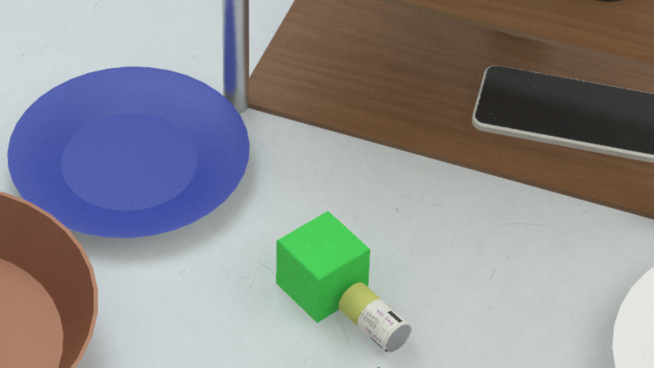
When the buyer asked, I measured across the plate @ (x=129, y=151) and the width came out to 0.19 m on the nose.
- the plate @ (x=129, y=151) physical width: 0.19 m.
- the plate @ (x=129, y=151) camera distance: 1.58 m.
